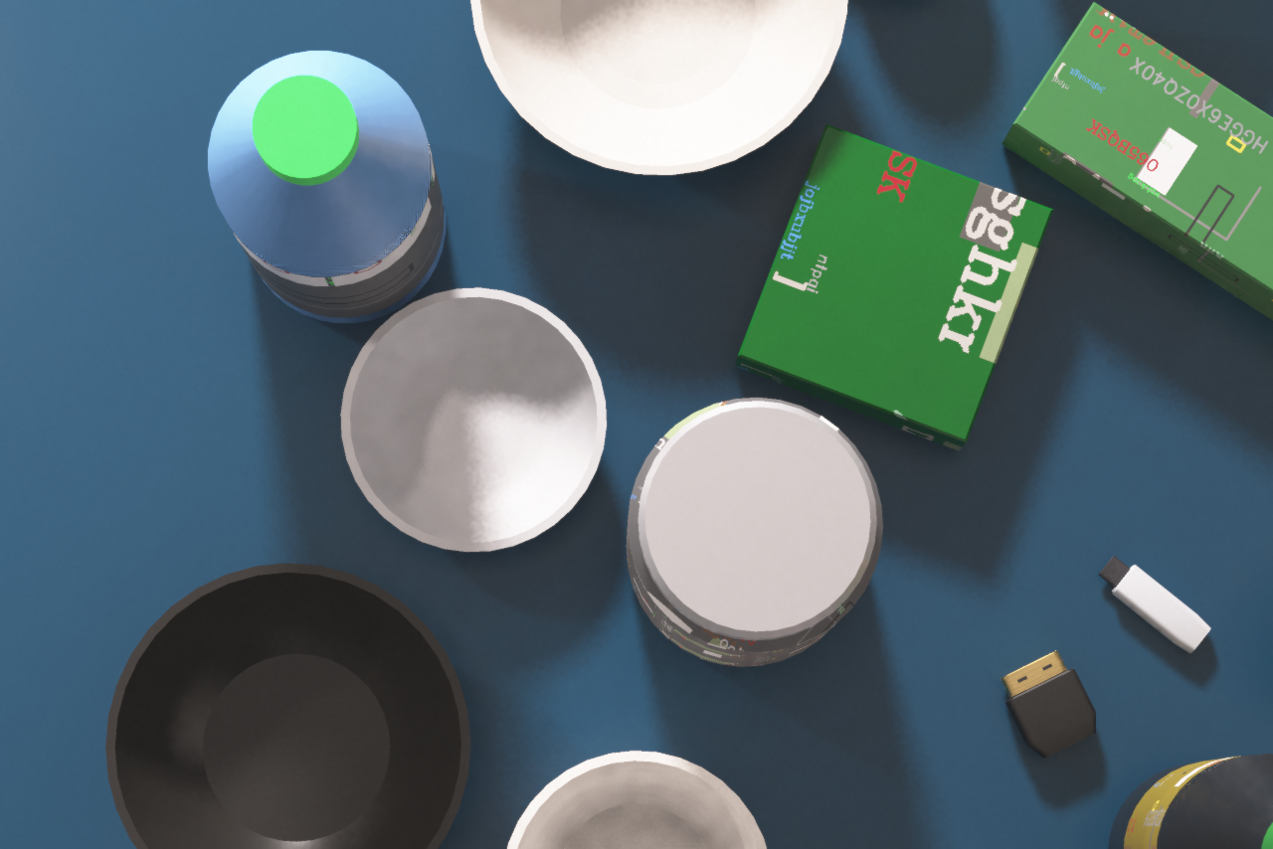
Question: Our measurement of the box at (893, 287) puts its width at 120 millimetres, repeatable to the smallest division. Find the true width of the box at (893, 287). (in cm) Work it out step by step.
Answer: Real size = 12.0 cm, as given
No estimate is needed, so the answer is 12.0 cm.
